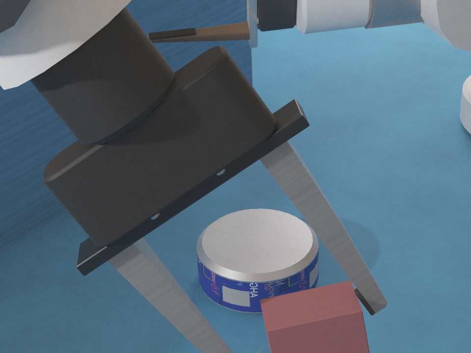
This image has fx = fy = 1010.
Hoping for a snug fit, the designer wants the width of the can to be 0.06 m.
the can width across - 0.08 m
